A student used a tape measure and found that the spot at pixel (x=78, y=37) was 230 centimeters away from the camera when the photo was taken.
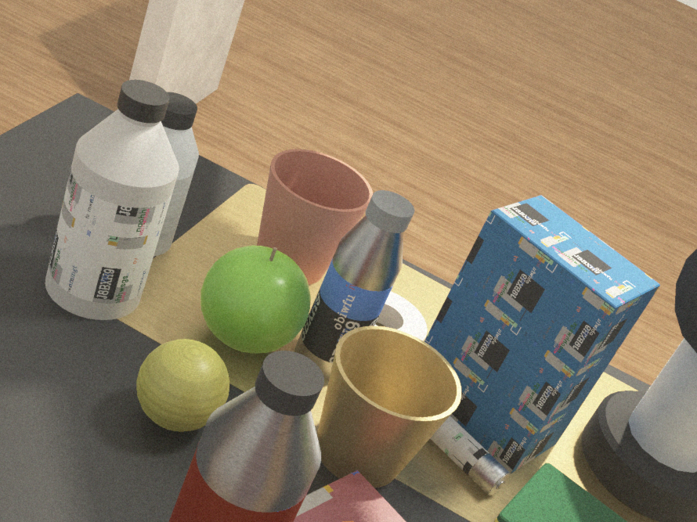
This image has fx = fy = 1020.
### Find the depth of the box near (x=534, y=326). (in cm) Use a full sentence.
The camera sees the box near (x=534, y=326) at a depth of 64 centimeters.

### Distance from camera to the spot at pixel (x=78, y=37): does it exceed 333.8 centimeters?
no

